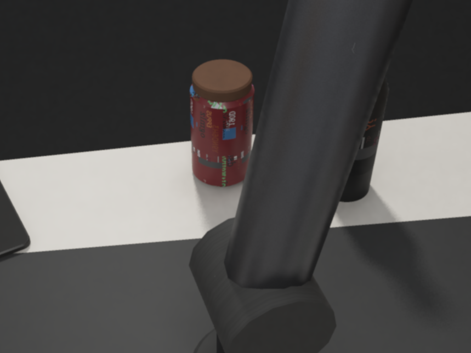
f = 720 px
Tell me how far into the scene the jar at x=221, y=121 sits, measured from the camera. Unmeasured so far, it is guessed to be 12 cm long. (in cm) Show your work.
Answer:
True span ≈ 14.6 cm
Edges: (222, 59), (222, 186)
Span in the image = 186 - 59 = 127 px
Distance from the camera = focal length · true span / span in the image = 720 · 14.6 / 127 = 82.8 cm
